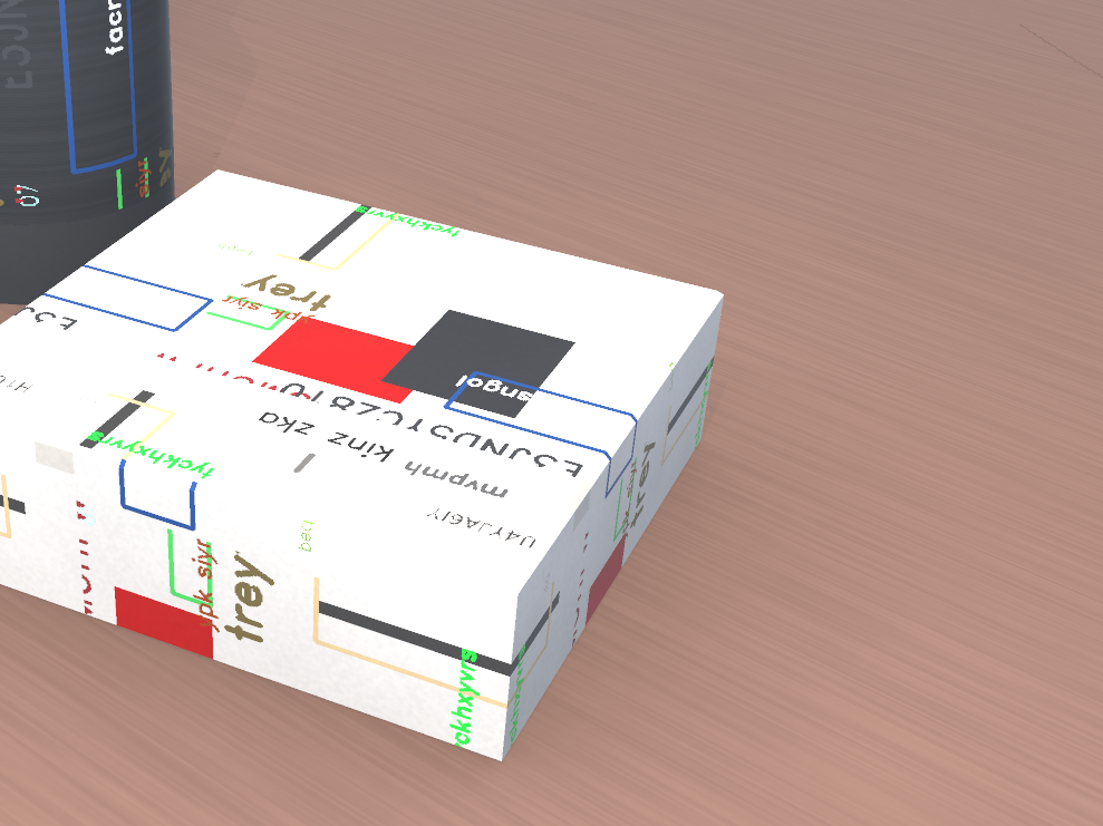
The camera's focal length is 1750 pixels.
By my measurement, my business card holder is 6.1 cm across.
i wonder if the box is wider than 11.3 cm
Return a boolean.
false

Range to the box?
21.2 cm

